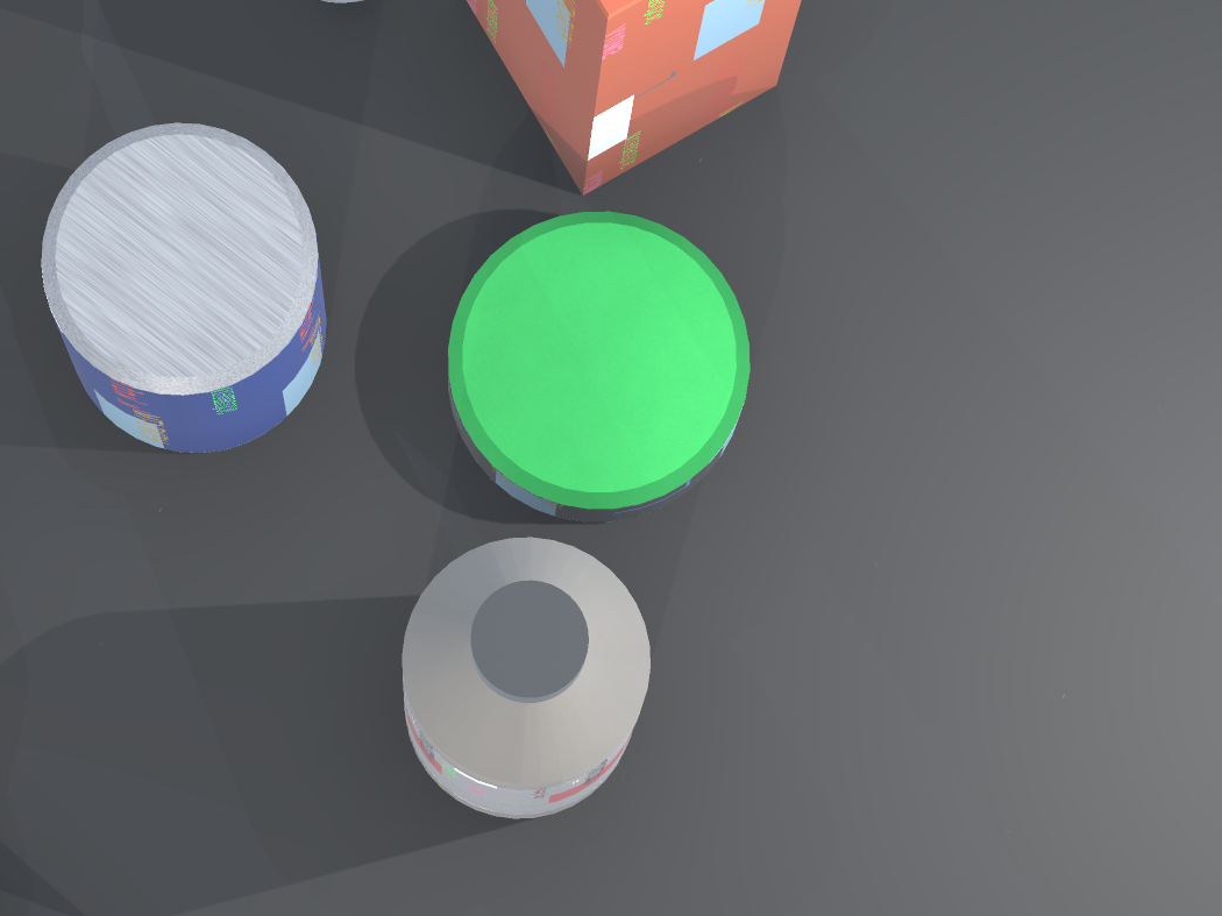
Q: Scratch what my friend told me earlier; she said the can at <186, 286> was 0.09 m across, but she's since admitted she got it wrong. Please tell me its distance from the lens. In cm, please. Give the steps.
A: Physical size: about 7.3 cm
Edge pixels: (49, 305), (321, 271)
Size in pixels = sqrt((321 - 49)^2 + (305 - 271)^2) = 274 px
Focal length: about 5110 px
Depth = focal length * physical size / size in pixels = 5110 * 7.3 / 274 = 136.1 cm
